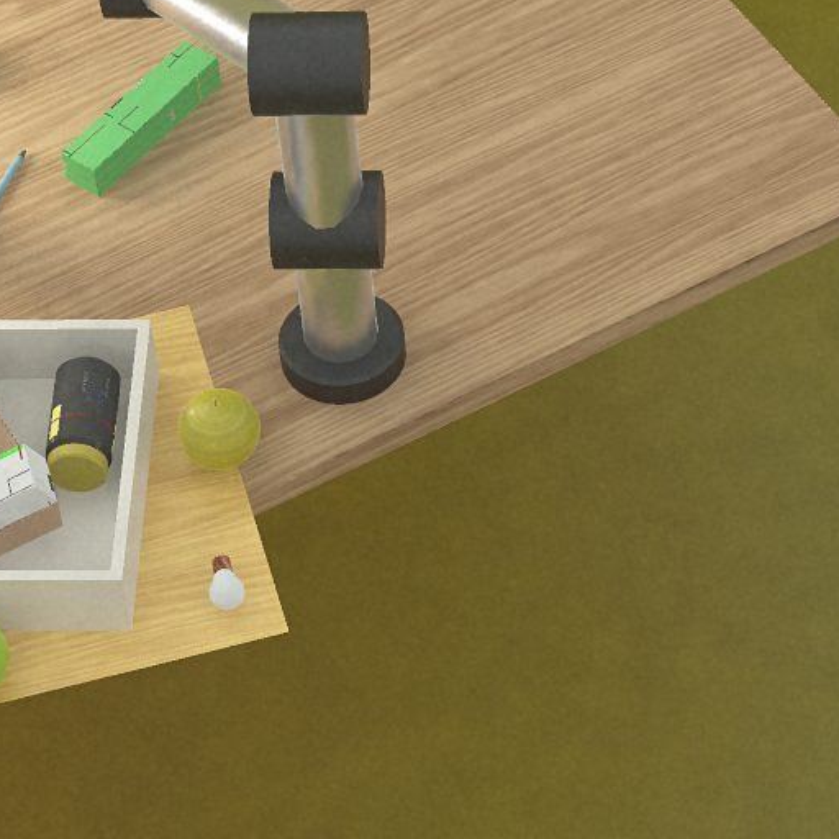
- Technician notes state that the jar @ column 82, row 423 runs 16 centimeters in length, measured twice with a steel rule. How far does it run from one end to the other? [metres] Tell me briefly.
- That's given as 0.16 metres.
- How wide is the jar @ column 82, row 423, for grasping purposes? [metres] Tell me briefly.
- 0.08 metres wide.
